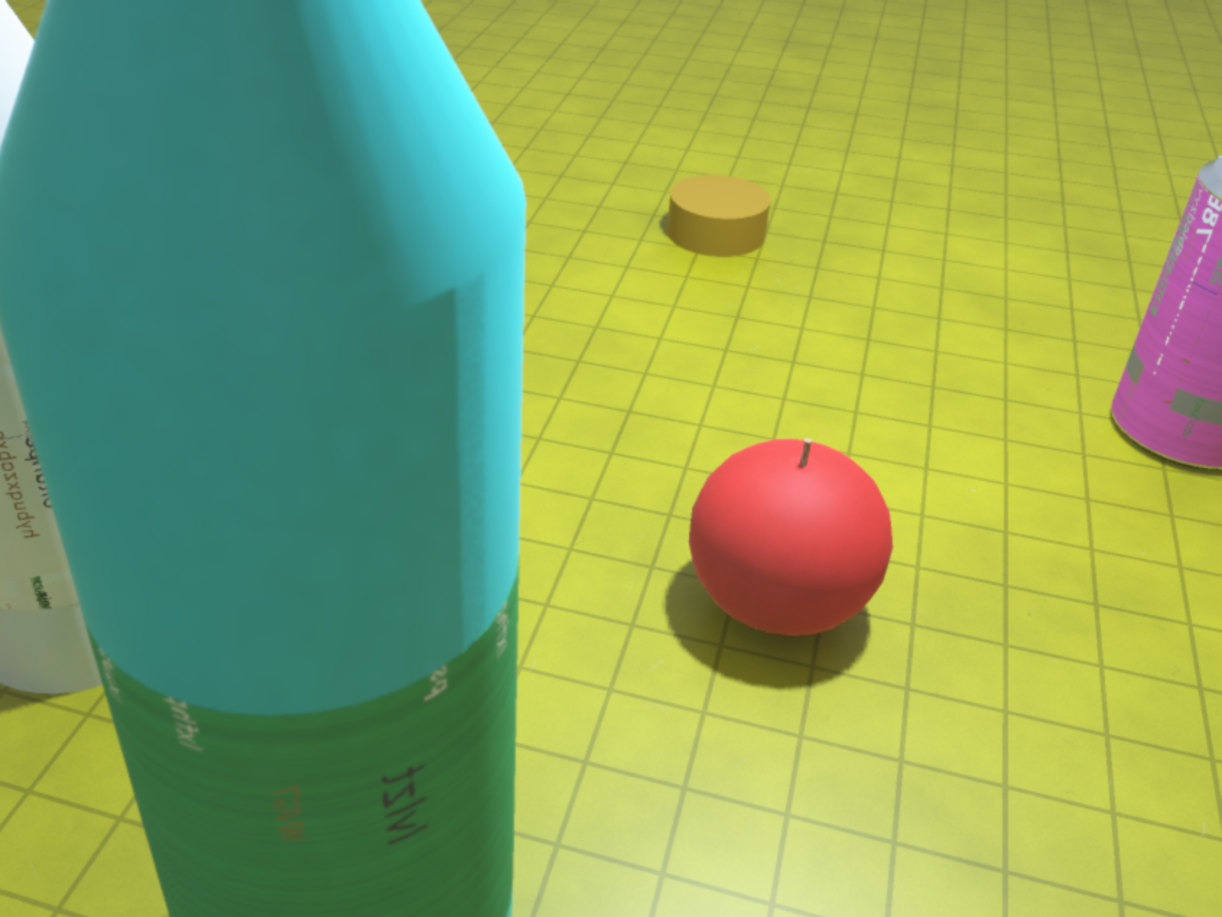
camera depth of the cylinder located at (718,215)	66.4 centimeters
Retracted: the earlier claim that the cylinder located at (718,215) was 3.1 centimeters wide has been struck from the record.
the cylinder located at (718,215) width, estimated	5.3 centimeters
